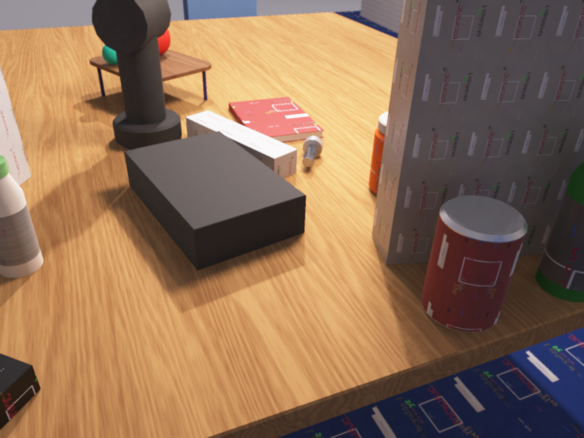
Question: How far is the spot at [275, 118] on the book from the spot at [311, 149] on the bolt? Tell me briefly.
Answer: Straight line: 156 millimeters.

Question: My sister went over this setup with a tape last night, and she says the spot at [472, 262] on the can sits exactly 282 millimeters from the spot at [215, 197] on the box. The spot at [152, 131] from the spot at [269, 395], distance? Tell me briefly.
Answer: I get 496 millimeters.

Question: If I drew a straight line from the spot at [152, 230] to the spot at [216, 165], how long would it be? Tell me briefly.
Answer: Straight line: 112 millimeters.

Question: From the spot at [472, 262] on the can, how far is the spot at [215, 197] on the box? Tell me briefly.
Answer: Straight line: 282 millimeters.

